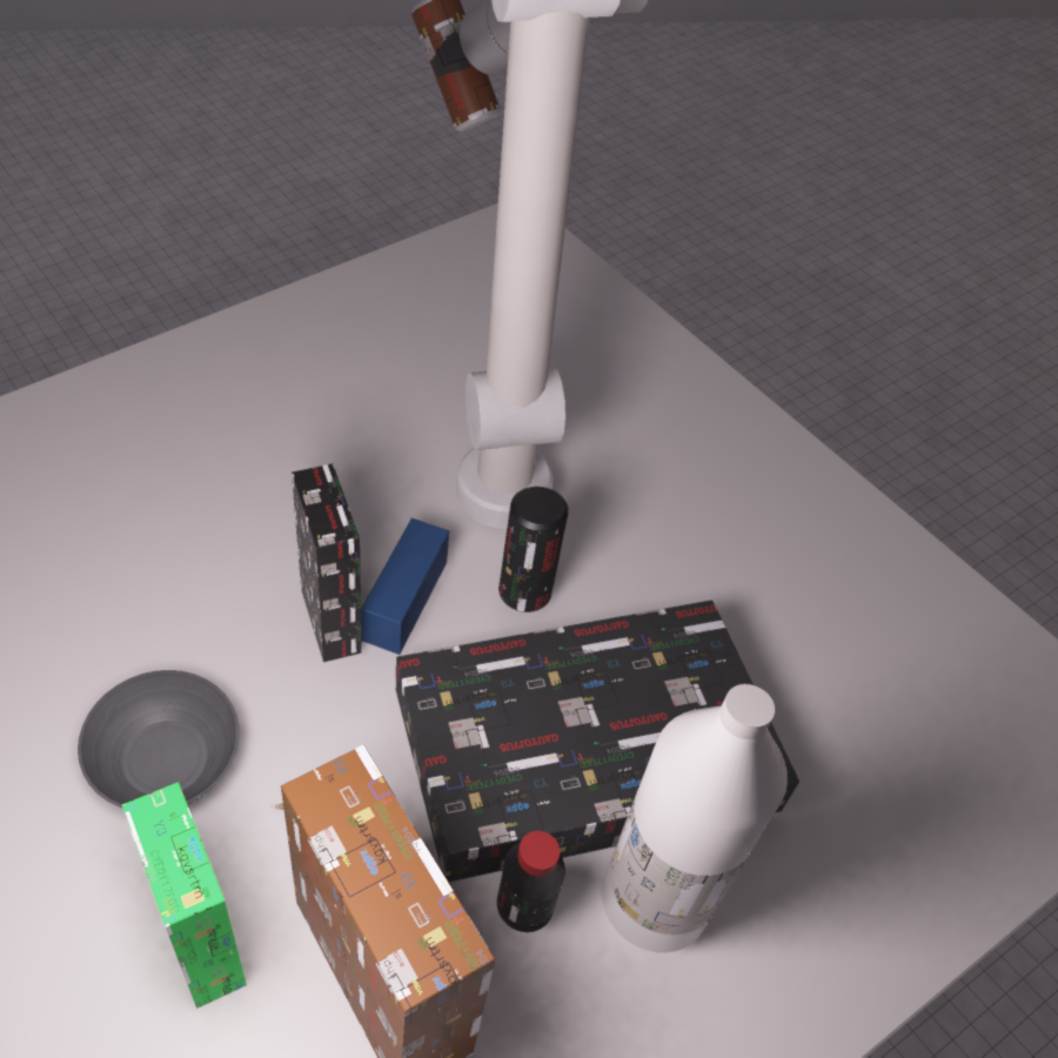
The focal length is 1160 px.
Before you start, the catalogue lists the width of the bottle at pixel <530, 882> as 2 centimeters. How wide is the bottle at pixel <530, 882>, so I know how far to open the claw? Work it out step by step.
Actual size = 2.0 cm (given)
Answer: 2.0 cm
